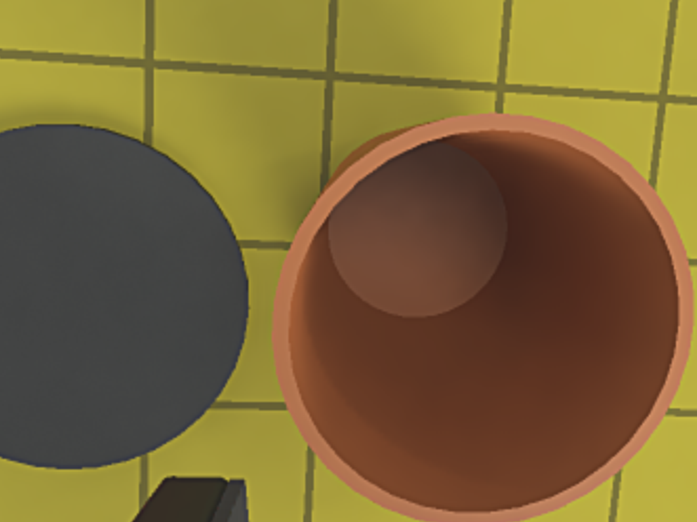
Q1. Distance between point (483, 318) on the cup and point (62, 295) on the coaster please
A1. about 11.4 centimetres

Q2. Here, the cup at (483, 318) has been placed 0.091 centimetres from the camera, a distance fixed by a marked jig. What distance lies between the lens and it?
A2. 0.091 centimetres can't be right. It looks like about 27.8 centimetres.

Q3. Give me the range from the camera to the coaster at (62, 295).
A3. about 28.4 centimetres

